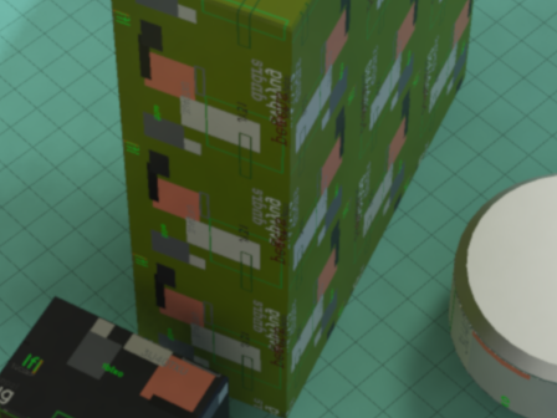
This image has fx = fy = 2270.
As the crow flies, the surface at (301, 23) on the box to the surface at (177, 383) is 5.7 inches.
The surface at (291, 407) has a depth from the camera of 29.5 inches.
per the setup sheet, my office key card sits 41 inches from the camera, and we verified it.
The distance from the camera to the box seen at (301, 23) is 23.4 inches.
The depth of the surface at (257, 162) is 25.2 inches.
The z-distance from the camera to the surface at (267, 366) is 28.6 inches.
